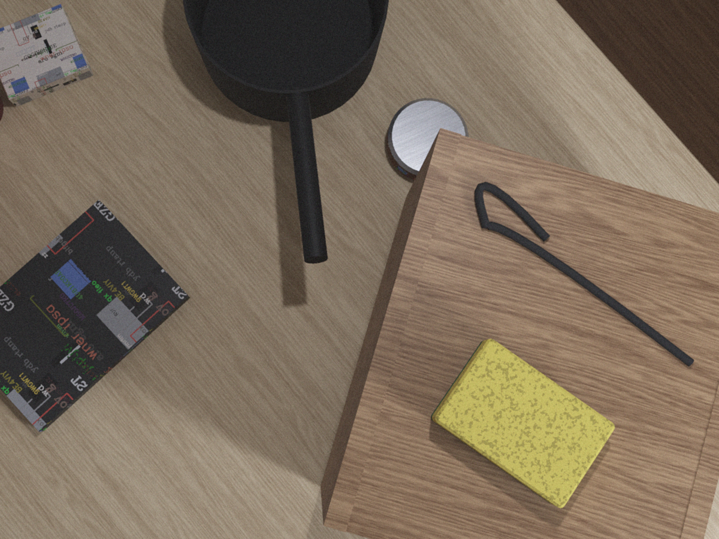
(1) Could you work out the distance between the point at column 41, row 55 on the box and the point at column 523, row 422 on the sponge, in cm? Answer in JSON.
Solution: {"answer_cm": 64.1}
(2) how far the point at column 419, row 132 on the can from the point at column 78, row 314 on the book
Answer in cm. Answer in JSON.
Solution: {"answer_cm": 39.8}
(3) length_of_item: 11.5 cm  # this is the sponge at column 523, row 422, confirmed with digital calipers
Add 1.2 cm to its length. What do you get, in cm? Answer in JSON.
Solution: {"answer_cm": 12.7}
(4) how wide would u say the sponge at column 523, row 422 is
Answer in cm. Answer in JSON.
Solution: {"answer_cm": 7.4}
